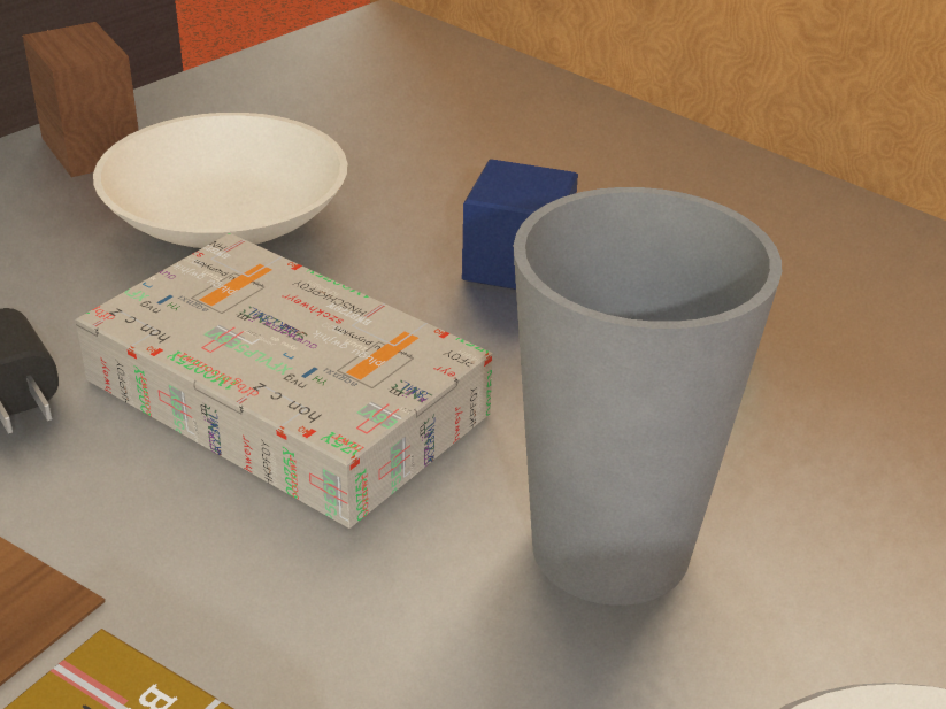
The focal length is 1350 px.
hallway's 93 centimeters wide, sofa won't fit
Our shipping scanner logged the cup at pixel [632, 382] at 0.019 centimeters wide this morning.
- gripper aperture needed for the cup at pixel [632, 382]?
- That 0.019 centimeters doesn't fit this picture. I'd estimate 5.8 centimeters.
